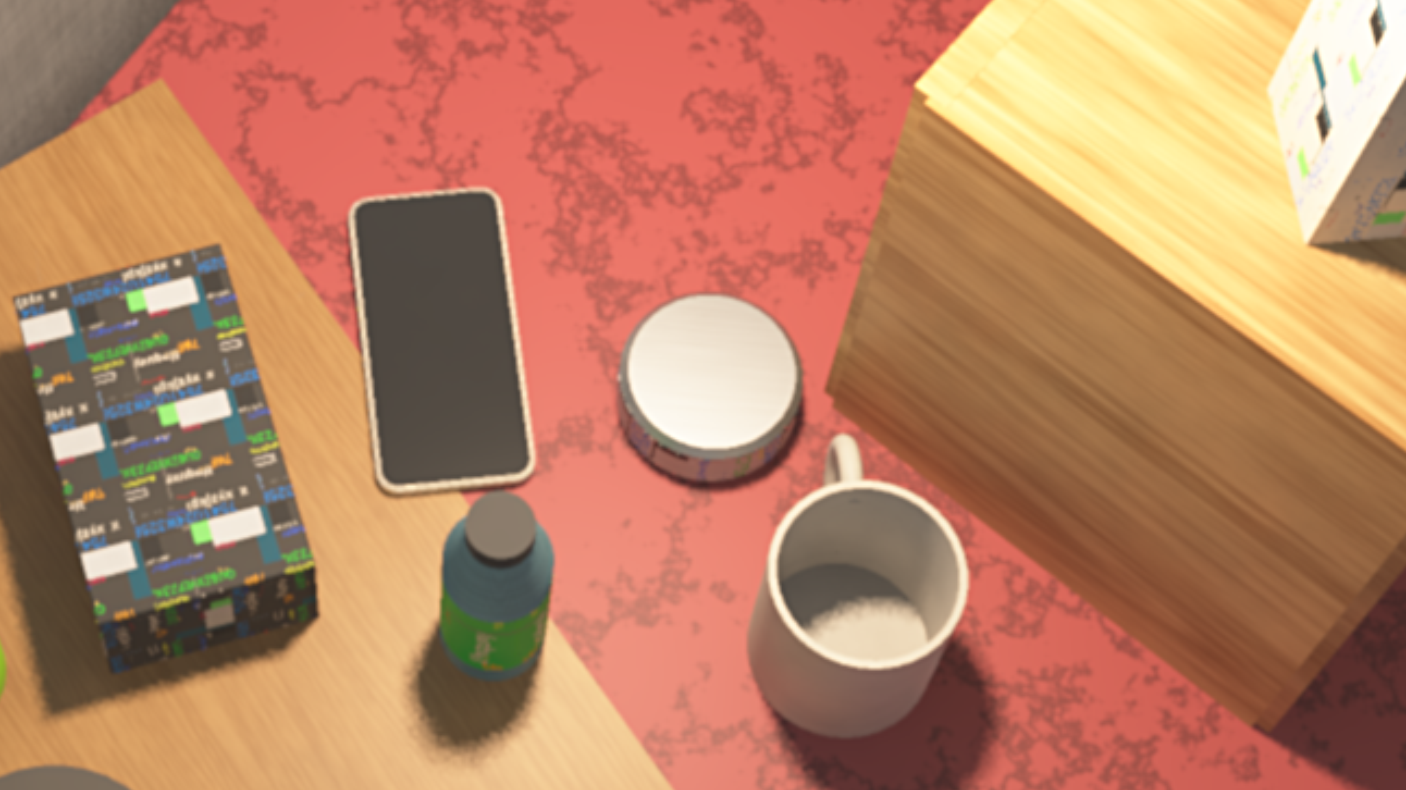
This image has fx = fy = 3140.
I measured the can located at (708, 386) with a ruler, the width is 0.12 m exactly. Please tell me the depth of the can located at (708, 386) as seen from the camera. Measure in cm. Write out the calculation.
Physical size ≈ 12.0 cm (as stated)
Edges: (617, 386), (802, 386)
Apparent size = 802 - 617 = 185 px
Depth = focal length × physical size / apparent size = 3140 × 12.0 / 185 = 203.7 cm
